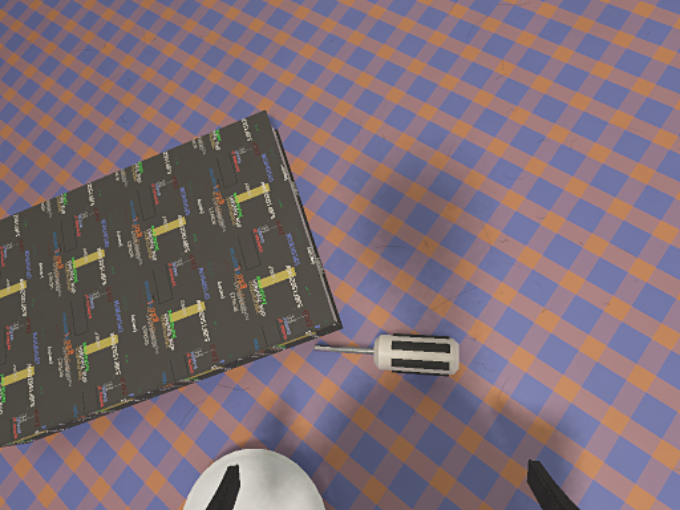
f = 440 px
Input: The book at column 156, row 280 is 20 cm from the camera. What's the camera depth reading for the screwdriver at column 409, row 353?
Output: 17.4 cm
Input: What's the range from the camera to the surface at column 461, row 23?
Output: 22.8 cm
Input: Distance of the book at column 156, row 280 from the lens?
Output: 20 cm
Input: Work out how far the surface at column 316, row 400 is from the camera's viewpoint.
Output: 19 cm
